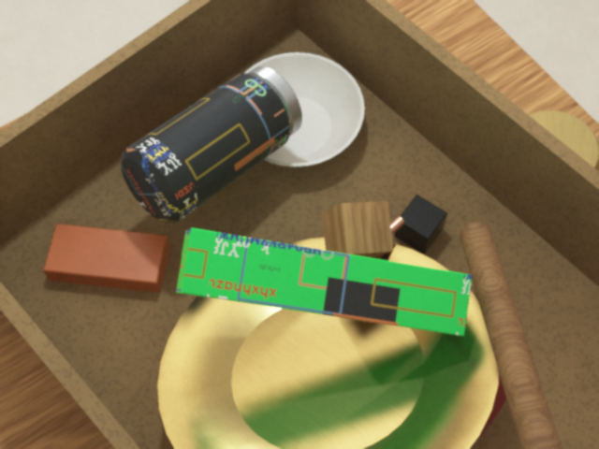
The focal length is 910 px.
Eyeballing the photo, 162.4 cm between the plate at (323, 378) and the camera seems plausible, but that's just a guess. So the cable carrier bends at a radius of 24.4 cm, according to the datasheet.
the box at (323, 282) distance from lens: 62.9 cm
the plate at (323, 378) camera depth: 68.1 cm
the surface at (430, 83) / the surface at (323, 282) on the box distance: 24 cm
